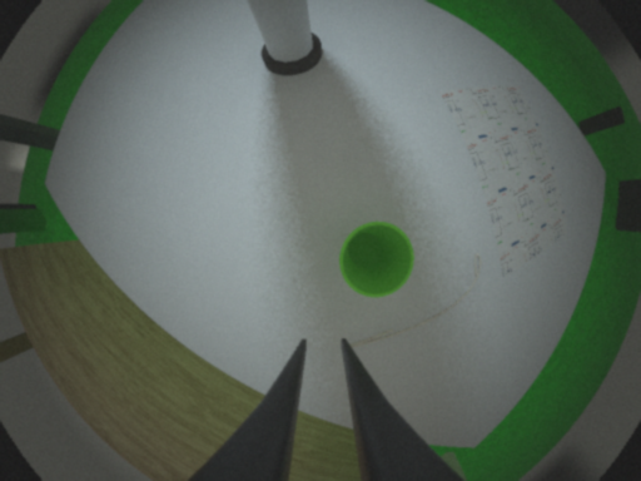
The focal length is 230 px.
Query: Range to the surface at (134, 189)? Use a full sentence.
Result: The scene depth at the surface at (134, 189) is 29.2 centimetres.
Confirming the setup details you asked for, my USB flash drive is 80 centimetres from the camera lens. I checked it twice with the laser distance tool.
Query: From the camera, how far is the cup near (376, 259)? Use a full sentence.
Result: The cup near (376, 259) sits 27.6 centimetres from the camera.
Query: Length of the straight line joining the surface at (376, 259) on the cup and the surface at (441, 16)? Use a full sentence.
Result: The vector from the surface at (376, 259) on the cup to the surface at (441, 16) has a length of 47.9 centimetres.
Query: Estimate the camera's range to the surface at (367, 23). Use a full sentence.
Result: The z-distance from the camera to the surface at (367, 23) is 25.2 centimetres.
